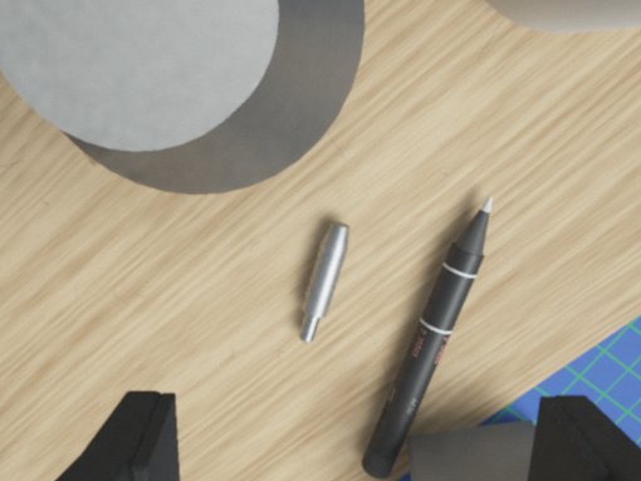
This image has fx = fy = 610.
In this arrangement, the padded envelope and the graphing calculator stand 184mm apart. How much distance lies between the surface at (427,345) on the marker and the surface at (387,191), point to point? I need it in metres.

0.053 m

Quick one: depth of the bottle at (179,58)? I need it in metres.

0.063 m

